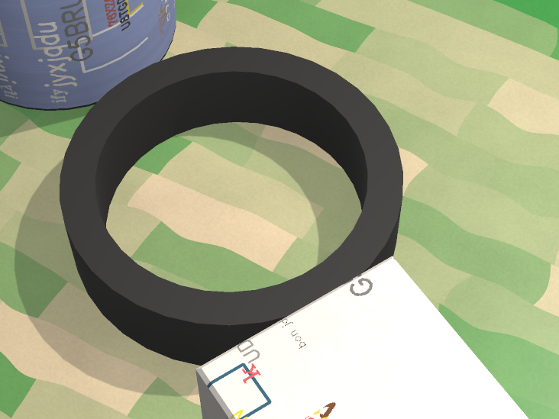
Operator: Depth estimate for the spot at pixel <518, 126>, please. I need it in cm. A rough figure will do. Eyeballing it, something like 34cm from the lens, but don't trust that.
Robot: The spot at pixel <518, 126> sits 37cm from the camera.
